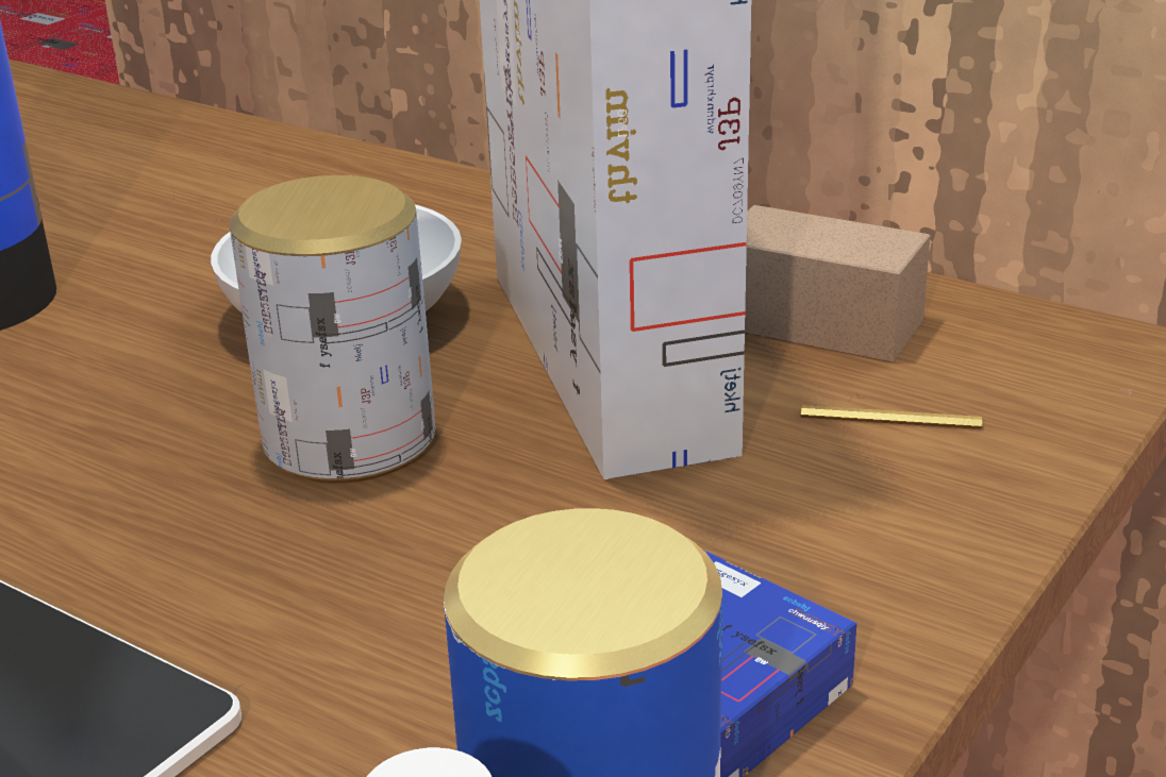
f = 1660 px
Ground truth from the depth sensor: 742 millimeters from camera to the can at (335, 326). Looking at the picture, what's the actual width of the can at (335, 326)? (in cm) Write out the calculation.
Distance from the camera ≈ 74.2 cm (from the question)
Edge pixels: (246, 337), (426, 320)
Apparent size = √((426 - 246)² + (337 - 320)²) = 181 px
Real size = distance from the camera × apparent size / focal length = 74.2 × 181 / 1660 = 8.1 cm
